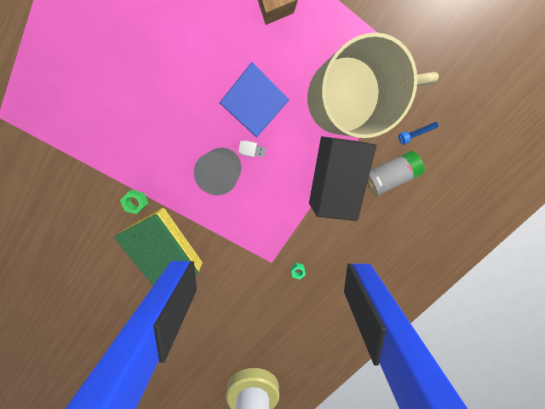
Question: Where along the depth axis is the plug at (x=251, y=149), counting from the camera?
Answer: around 30.8cm

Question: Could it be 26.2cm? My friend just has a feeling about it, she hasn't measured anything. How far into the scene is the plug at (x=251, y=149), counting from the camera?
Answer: around 30.8cm

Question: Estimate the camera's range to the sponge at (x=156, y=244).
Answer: around 31.7cm

